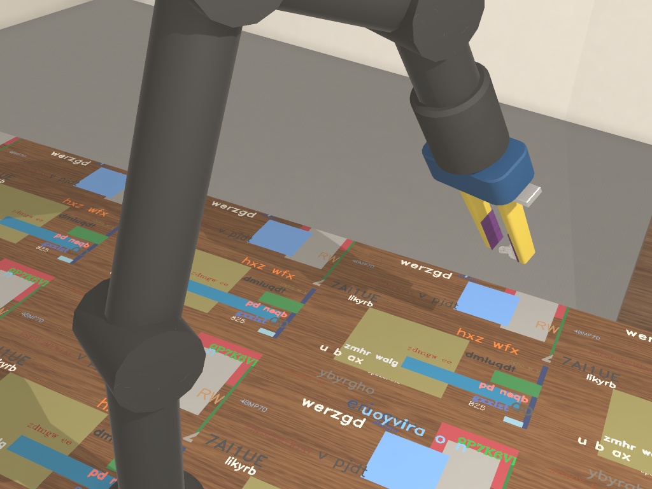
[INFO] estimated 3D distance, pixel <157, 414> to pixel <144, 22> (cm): 382.7
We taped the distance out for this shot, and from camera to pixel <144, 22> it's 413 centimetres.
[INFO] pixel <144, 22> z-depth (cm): 413
